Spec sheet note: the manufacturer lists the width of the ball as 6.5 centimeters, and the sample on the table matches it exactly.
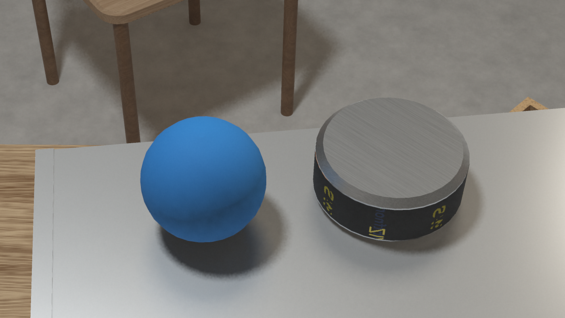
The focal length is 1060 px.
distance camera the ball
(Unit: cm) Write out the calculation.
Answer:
Actual size ≈ 6.5 cm (from the question)
Edge pixels: (158, 223), (247, 135)
Apparent size = √((247 - 158)² + (223 - 135)²) = 125 px
Distance from the camera = focal length · actual size / apparent size = 1060 · 6.5 / 125 = 55.1 cm
